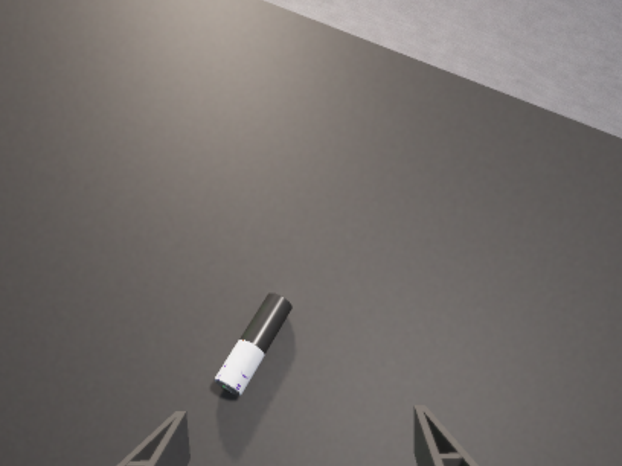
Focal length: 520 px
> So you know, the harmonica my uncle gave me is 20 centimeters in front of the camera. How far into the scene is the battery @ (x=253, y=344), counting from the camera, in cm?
Around 24.1 centimeters.
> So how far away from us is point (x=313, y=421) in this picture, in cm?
I'd say 23.9 centimeters.
